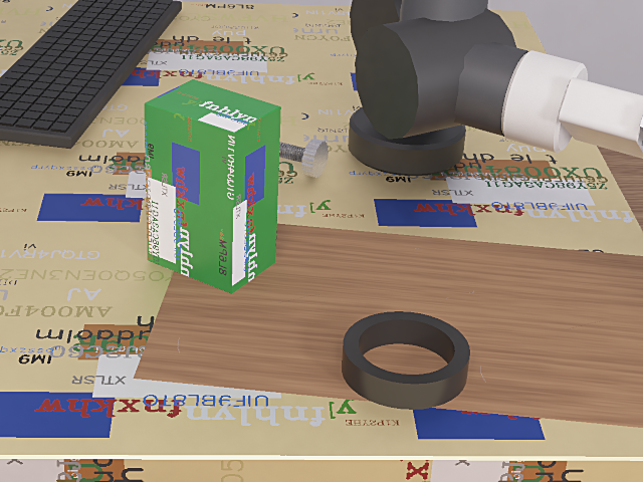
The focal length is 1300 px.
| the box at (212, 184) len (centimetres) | 17.1 |
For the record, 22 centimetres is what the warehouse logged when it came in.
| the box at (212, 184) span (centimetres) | 22 |
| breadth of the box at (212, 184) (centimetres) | 14.6 |
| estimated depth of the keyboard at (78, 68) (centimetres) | 192.3 |
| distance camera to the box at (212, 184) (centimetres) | 139.2 |
